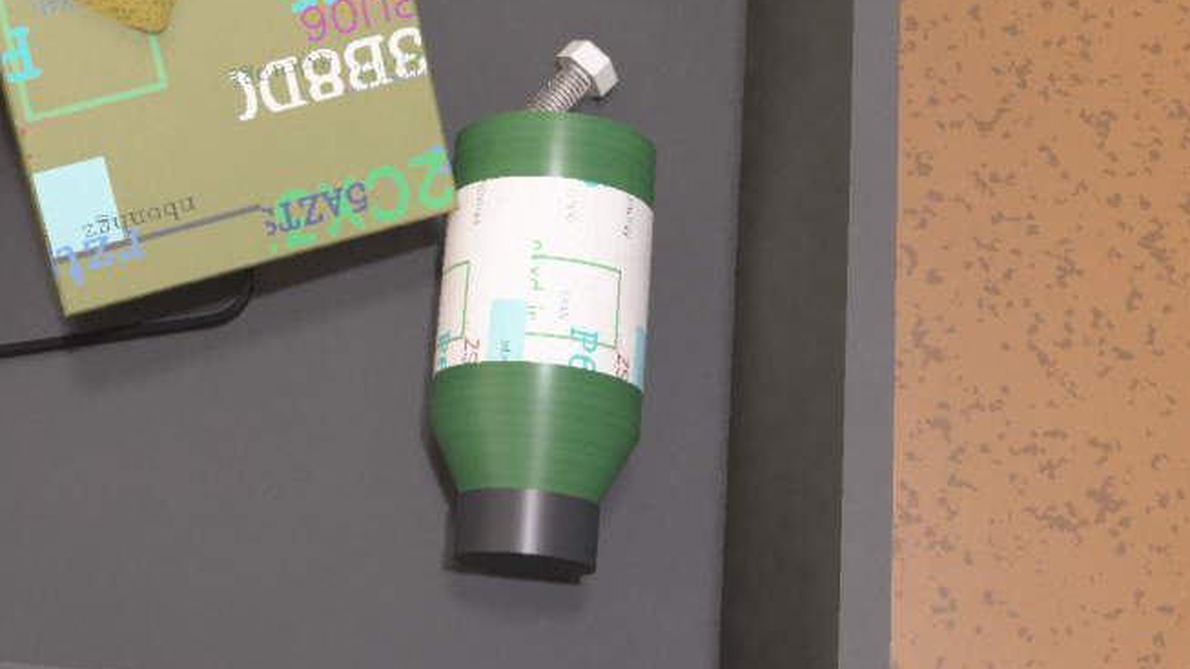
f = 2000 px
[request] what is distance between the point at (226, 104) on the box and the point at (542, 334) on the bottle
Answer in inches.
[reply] 3 in
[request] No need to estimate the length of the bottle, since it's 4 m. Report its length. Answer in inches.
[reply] About 4 in, going by the photo. Is 4 m a typo?
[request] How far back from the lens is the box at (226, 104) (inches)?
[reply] 16 in
